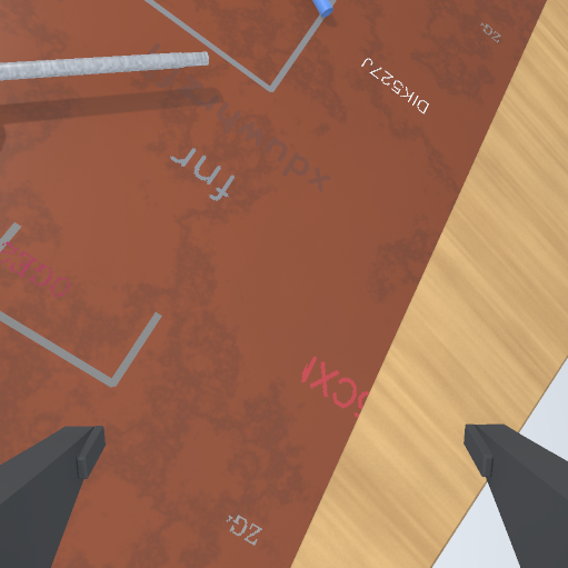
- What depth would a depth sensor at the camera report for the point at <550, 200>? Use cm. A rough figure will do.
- 30 centimetres
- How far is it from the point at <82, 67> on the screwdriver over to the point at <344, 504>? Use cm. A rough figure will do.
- 18 centimetres
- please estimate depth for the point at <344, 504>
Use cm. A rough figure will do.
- 22 centimetres
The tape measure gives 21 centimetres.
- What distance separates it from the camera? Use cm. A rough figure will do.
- 21 centimetres
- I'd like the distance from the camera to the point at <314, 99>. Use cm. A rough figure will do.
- 25 centimetres
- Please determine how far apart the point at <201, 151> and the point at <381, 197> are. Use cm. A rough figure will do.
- 8 centimetres
